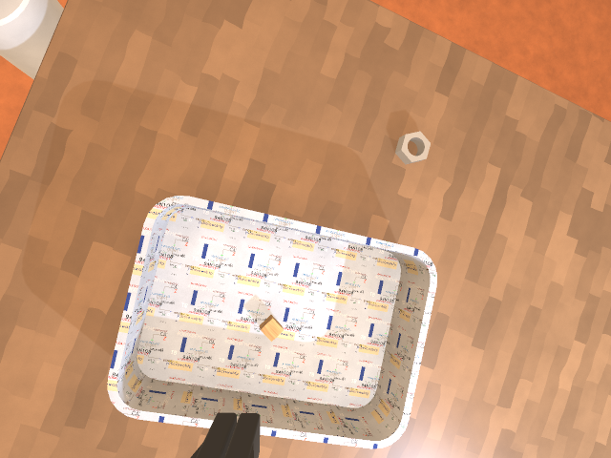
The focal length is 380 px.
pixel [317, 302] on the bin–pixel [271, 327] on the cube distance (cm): 6
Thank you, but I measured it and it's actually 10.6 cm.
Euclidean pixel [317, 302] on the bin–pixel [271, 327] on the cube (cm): 10.6
